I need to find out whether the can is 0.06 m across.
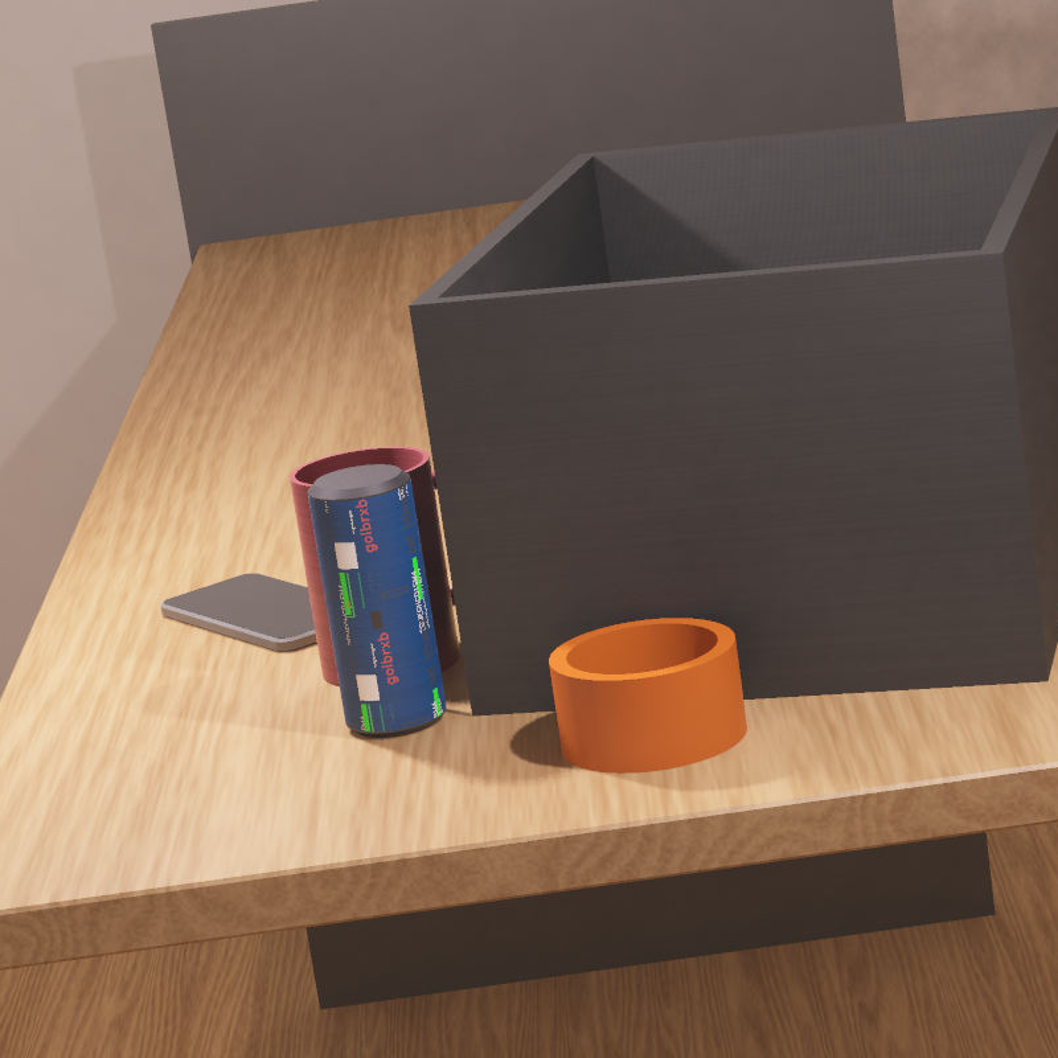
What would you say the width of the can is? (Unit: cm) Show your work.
Depth ≈ 174.2 cm
Edges: (327, 609), (428, 593)
Apparent span = √((428 − 327)² + (609 − 593)²) = 102 px
Focal length ≈ 3400 px
Real span = depth × apparent span ÷ focal length = 174.2 × 102 ÷ 3400 = 5.2 cm
